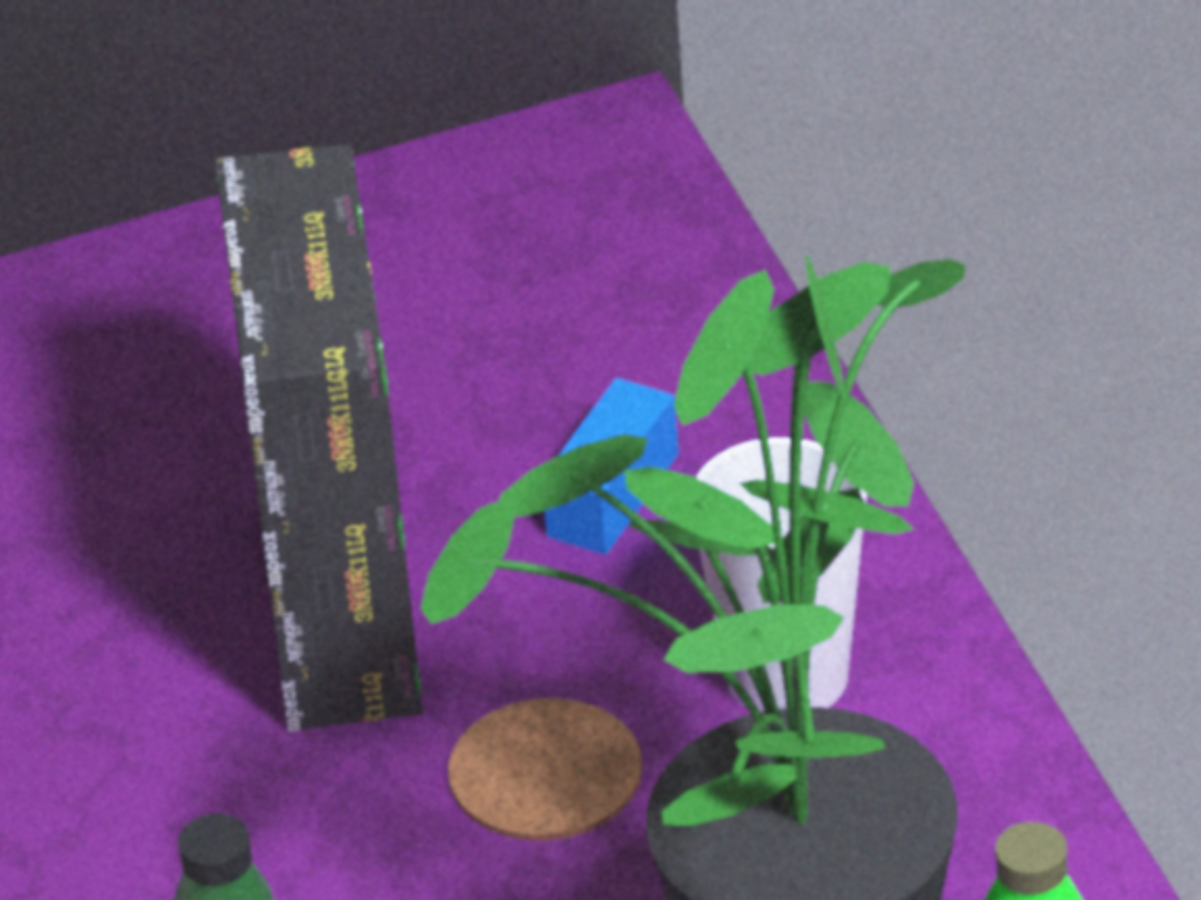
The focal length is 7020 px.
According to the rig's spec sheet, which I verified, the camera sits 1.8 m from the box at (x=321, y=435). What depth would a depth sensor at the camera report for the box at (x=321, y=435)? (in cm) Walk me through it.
Distance ≈ 180.0 cm, as given
Answer: 180.0 cm
